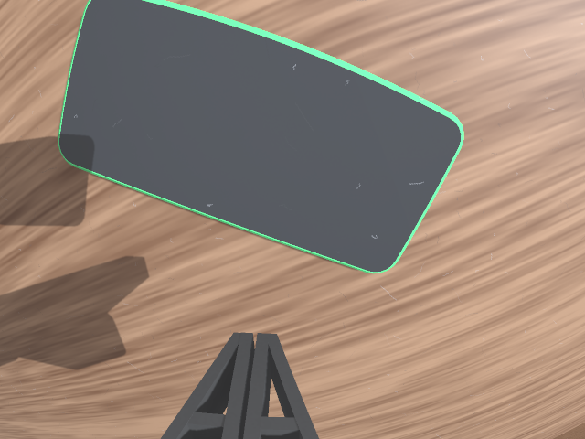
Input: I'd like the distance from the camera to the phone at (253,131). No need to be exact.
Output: 5 in
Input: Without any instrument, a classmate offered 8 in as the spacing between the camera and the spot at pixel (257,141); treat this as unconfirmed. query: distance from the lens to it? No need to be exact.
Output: 5 in
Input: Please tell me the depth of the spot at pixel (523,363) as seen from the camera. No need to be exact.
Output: 8 in
